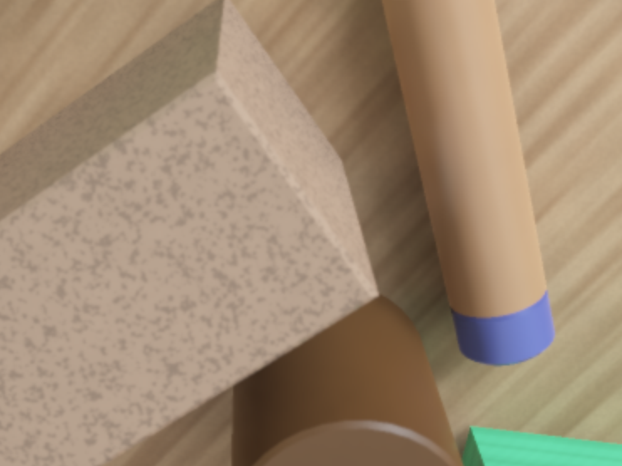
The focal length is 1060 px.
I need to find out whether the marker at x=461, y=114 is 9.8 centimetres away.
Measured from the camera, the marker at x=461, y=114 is 16.9 centimetres away.
